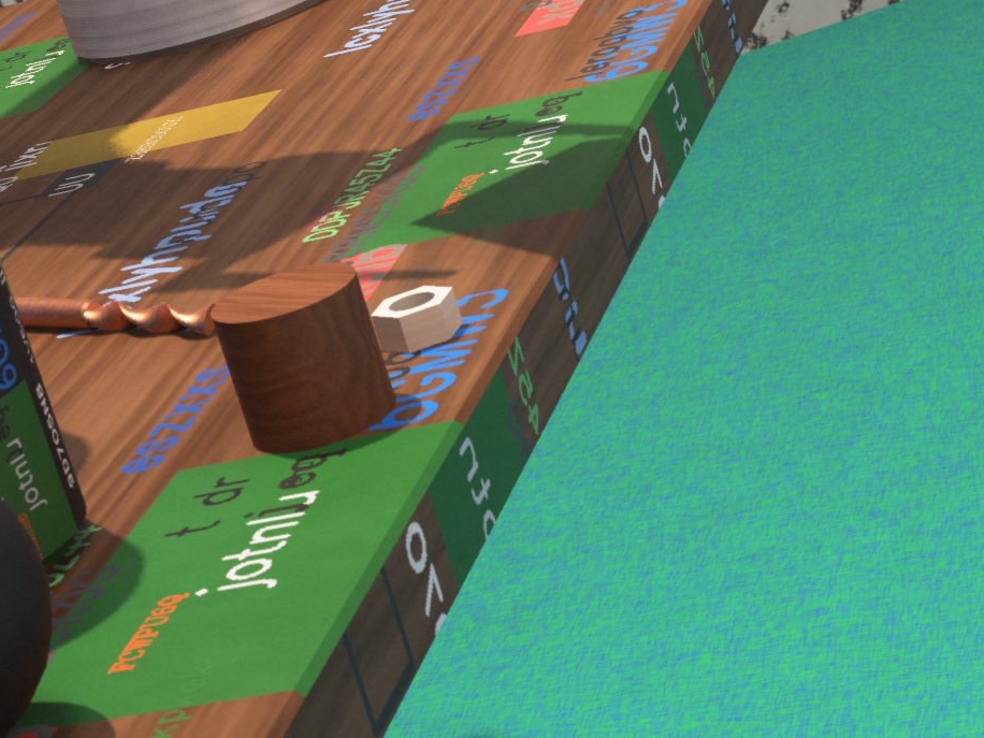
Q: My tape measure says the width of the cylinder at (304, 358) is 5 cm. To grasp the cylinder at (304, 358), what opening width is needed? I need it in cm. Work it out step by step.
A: Actual span = 5.0 cm (from the question)
There's nothing to calculate: the width is 5.0 cm.
